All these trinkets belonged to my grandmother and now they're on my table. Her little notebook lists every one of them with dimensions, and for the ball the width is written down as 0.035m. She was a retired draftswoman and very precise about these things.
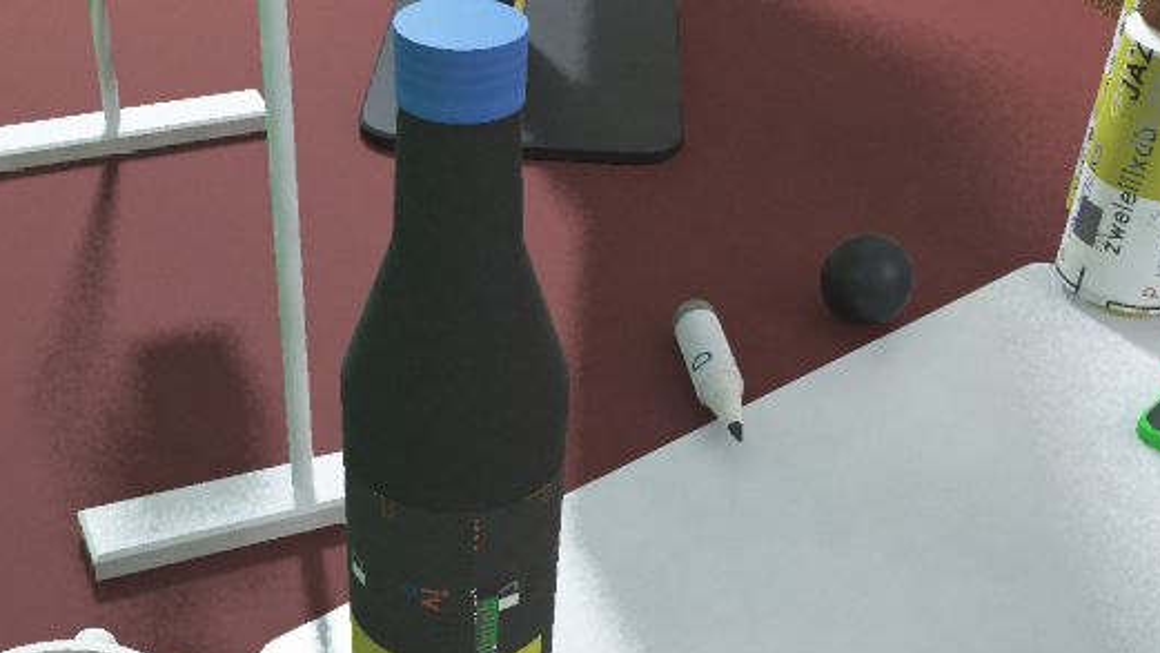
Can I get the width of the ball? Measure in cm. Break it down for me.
Physical size = 3.5 cm, as given
No estimate is needed, so the answer is 3.5 cm.
